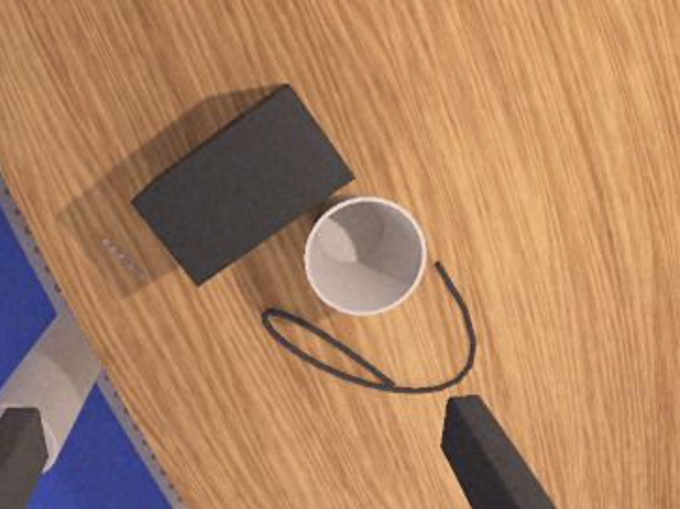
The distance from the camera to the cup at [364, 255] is 55.1 centimetres.
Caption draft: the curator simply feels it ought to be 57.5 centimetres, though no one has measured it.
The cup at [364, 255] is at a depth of 55.1 centimetres.
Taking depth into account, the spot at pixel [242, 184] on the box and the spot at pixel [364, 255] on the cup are 15.8 centimetres apart.
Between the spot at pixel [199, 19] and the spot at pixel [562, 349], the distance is 46.3 centimetres.
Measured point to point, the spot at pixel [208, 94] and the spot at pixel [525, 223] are 30.4 centimetres apart.
